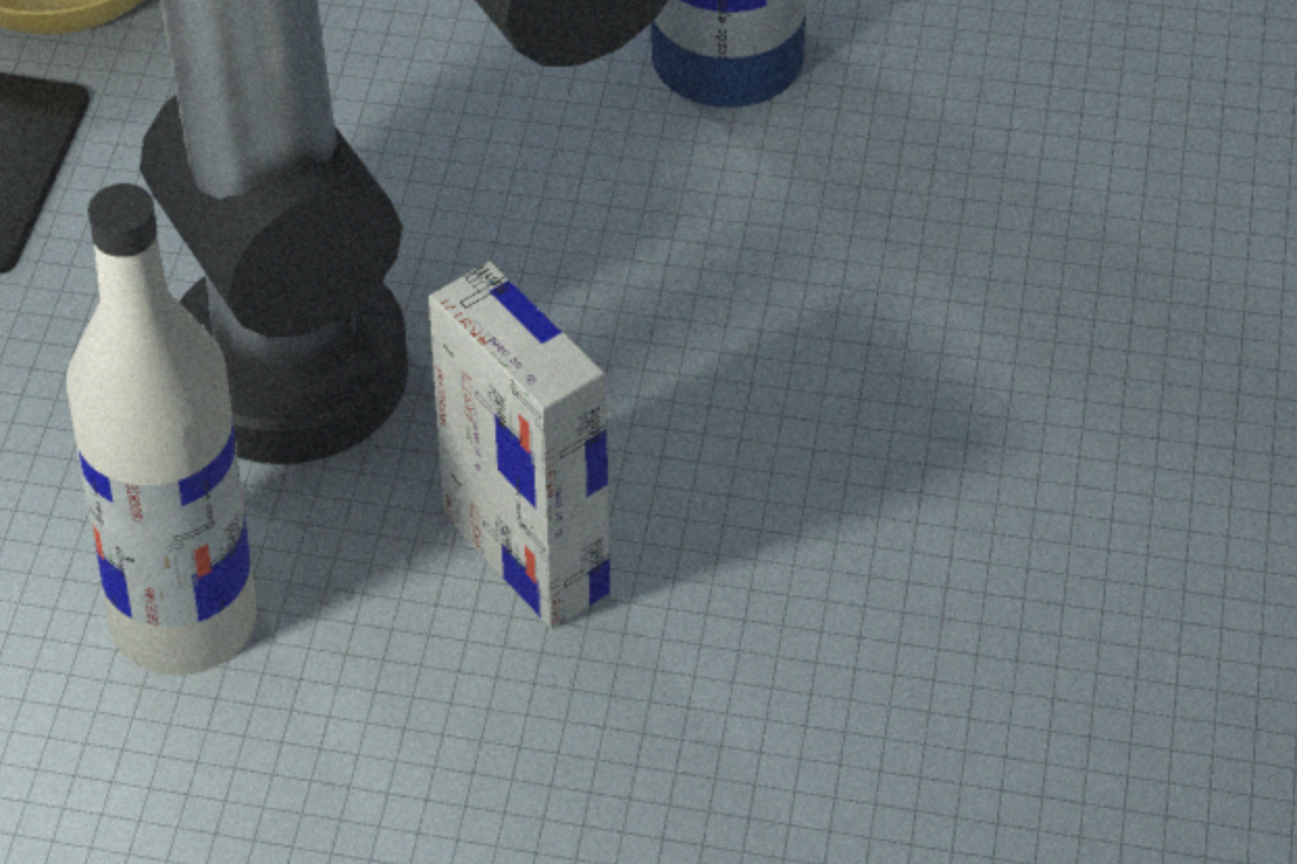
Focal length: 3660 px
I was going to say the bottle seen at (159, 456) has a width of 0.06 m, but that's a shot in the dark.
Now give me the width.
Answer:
0.07 m
